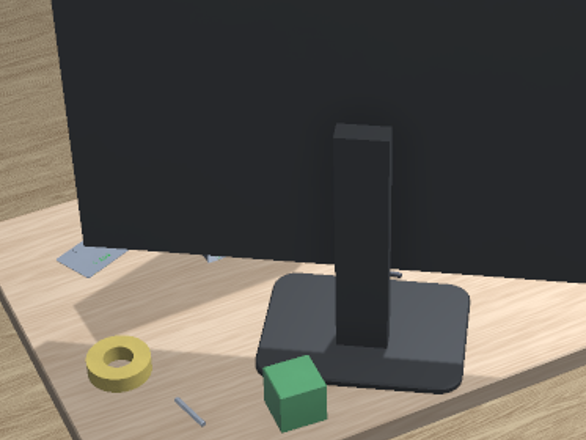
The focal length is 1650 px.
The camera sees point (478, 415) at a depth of 291 cm.
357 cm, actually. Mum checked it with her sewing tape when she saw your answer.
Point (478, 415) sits 357 cm from the camera.
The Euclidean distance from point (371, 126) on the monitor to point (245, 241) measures 25 cm.
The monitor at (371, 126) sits 197 cm from the camera.
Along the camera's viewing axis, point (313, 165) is 203 cm out.
